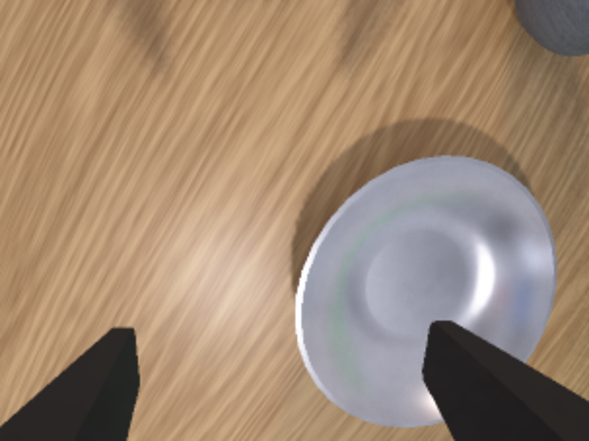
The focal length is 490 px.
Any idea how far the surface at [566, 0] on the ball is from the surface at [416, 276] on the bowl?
Roughly 18.7 centimeters.

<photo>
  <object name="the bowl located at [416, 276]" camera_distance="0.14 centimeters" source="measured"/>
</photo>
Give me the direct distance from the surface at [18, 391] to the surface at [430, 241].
Roughly 29.4 centimeters.

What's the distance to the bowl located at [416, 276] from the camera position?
That 0.14 centimeters doesn't fit this picture. I'd estimate 30.2 centimeters.

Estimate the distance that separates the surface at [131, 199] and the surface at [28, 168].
Roughly 6.6 centimeters.

